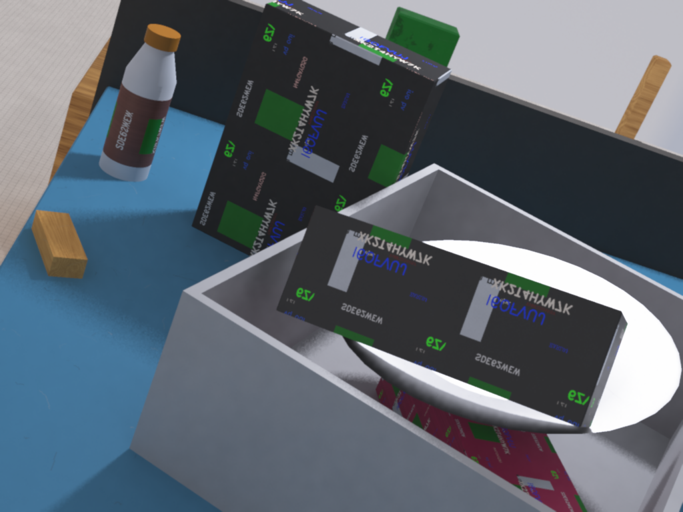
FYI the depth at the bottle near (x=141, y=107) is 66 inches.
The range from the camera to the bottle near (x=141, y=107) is 66 inches.
